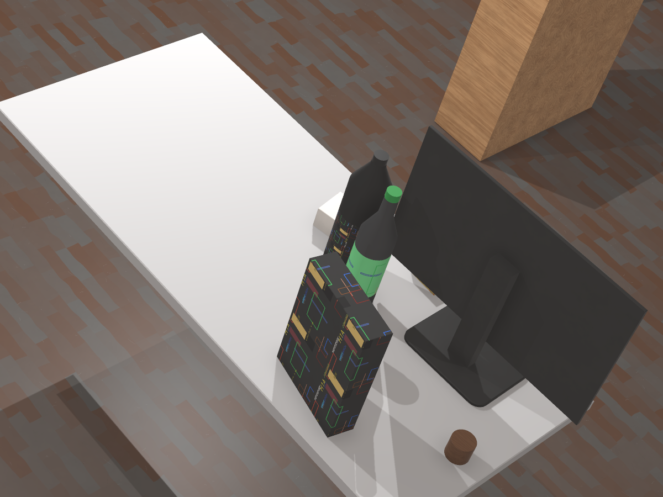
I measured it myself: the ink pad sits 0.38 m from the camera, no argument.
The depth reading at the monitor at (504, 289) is 2.57 m.
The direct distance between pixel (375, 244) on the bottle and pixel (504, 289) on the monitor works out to 0.26 m.
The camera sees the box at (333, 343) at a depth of 2.44 m.
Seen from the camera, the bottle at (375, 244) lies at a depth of 2.65 m.
